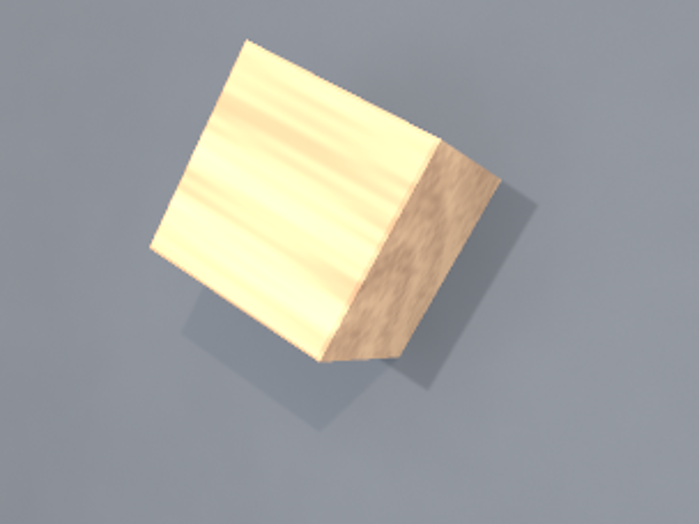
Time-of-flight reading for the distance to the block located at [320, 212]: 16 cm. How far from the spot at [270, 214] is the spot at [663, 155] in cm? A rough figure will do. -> 8 cm
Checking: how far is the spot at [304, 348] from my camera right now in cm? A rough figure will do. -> 16 cm
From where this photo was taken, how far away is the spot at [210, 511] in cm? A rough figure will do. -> 22 cm
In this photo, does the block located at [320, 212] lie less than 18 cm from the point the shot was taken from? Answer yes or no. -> Yes
